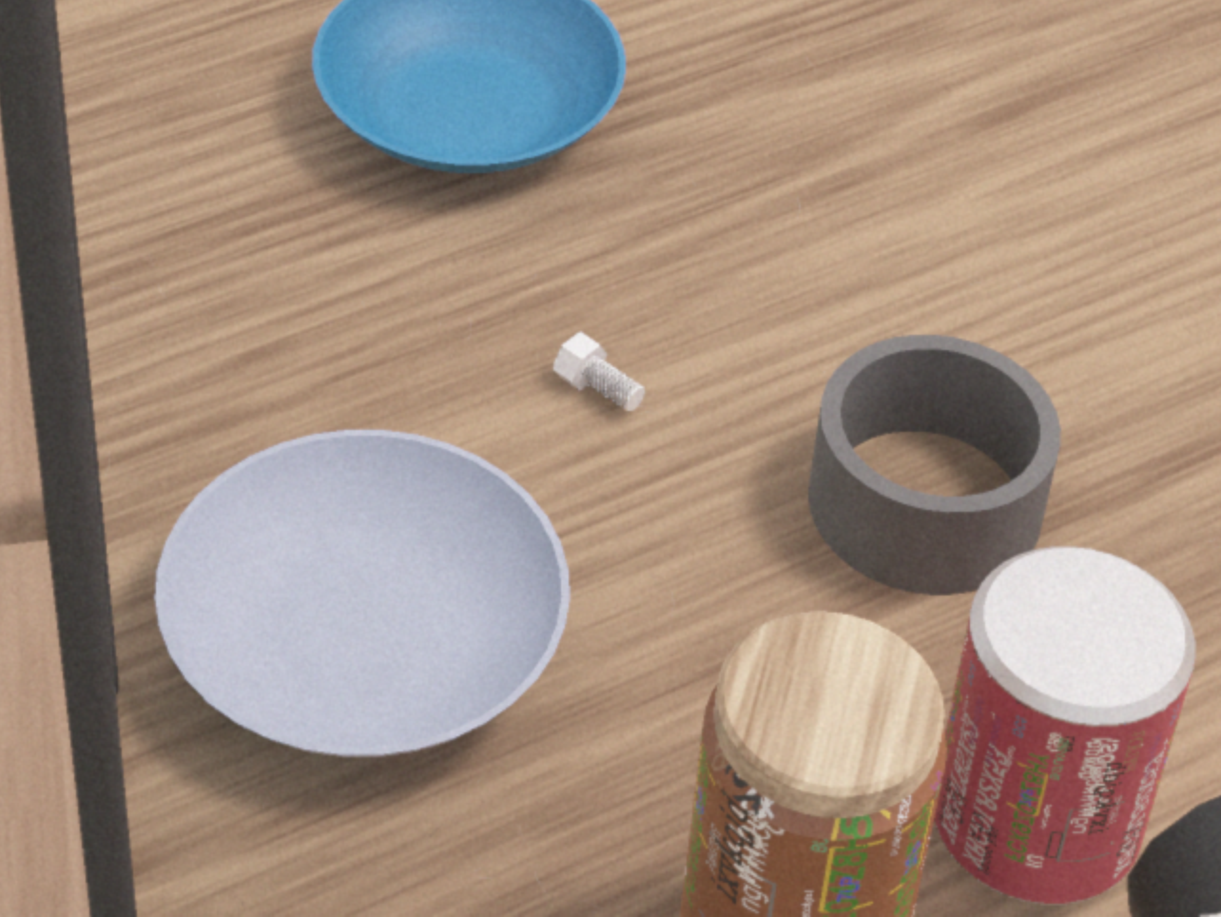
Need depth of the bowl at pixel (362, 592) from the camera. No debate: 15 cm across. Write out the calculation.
True size = 15.0 cm (given)
Edge pixels: (156, 593), (567, 593)
Apparent size = 567 - 156 = 411 px
Focal length: about 2960 px
Depth = focal length * true size / apparent size = 2960 * 15.0 / 411 = 108.0 cm
